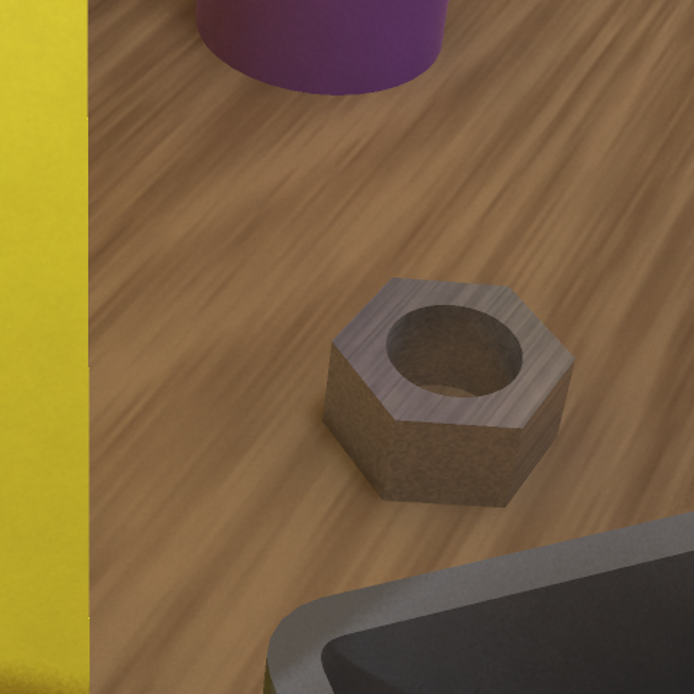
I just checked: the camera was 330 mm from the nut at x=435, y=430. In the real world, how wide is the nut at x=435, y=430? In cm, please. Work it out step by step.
Distance: about 33.0 cm (from the question)
Edges: (327, 384), (564, 402)
Span in the image = sqrt((564 - 327)^2 + (402 - 384)^2) = 238 px
Focal length: about 1800 px
Actual span = distance * span in the image / focal length = 33.0 * 238 / 1800 = 4.4 cm
